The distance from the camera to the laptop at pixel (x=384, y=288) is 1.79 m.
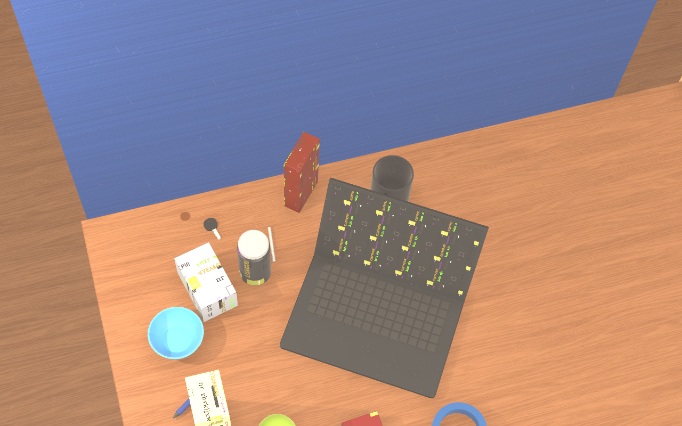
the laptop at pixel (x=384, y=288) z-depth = 1.79 m
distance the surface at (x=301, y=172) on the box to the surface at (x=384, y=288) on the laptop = 0.23 m
